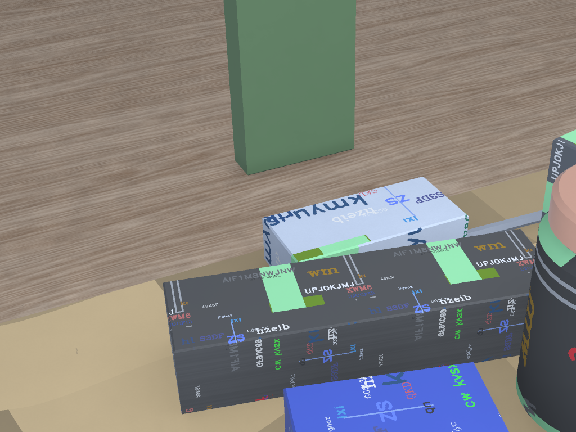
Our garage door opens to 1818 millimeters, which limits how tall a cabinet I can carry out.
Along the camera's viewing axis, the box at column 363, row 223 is 439 millimeters out.
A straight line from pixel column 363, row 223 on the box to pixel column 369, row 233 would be 9 millimeters long.
